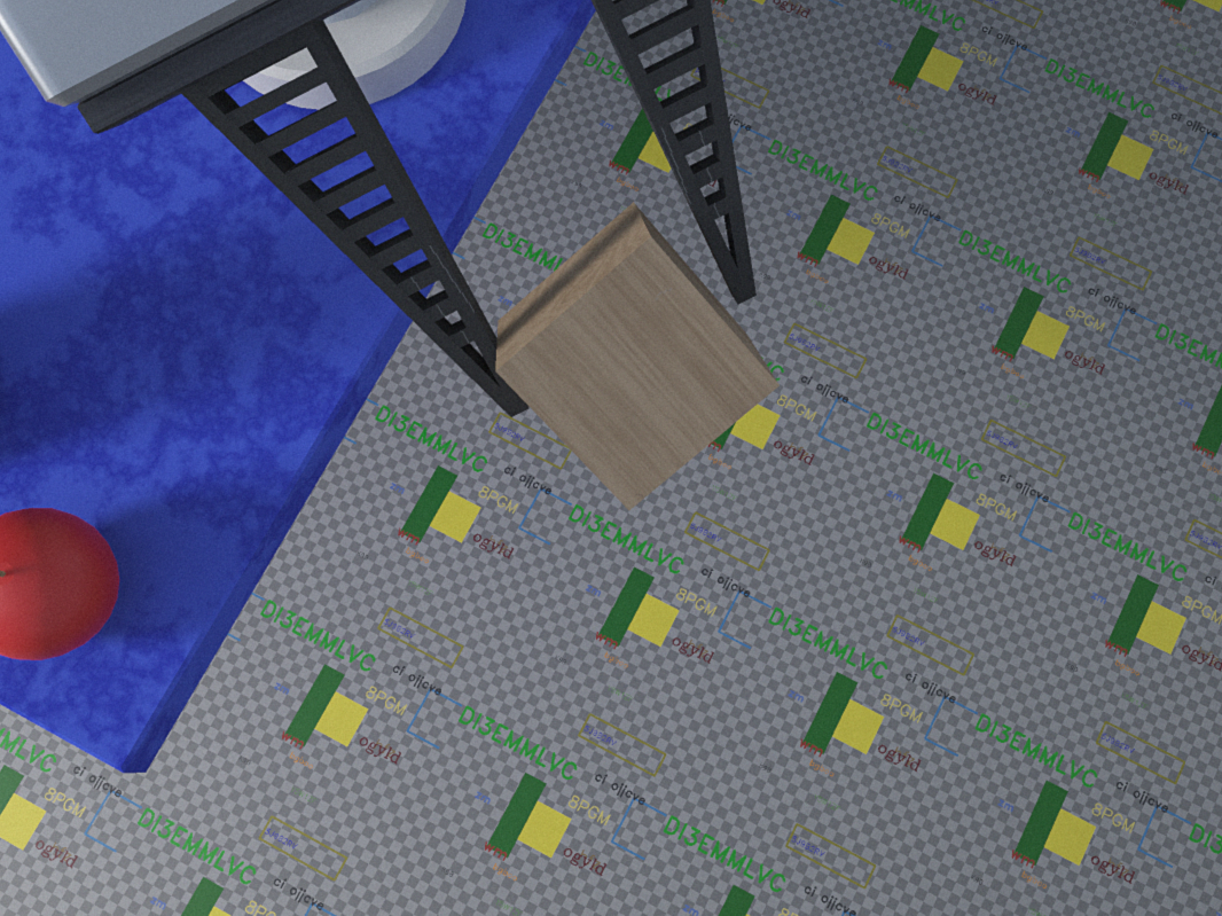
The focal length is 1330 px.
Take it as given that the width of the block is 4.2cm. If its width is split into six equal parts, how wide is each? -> 0.7cm
